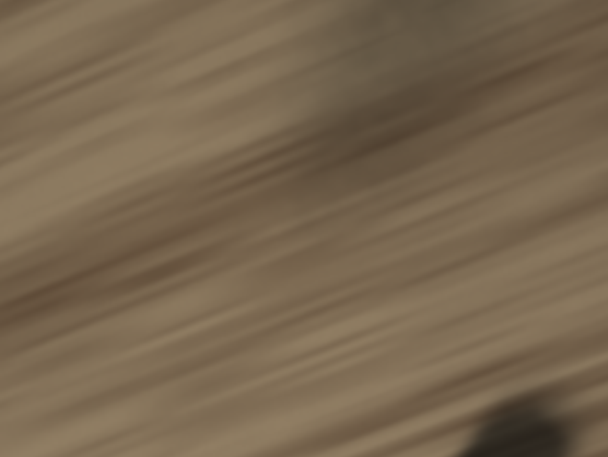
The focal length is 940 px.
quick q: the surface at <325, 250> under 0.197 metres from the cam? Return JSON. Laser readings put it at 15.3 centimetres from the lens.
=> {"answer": true}
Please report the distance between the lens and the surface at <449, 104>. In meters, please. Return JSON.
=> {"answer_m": 0.149}
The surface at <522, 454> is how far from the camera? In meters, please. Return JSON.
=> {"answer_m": 0.161}
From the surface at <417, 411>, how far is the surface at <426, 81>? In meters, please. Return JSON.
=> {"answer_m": 0.055}
